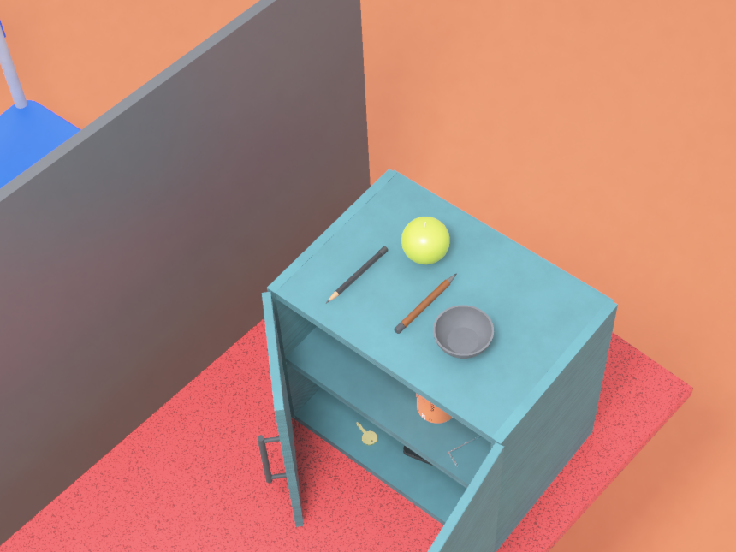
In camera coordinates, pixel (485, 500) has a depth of 194 centimeters.
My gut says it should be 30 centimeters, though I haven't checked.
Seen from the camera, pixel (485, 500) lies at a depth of 194 centimeters.
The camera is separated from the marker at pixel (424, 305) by 203 centimeters.
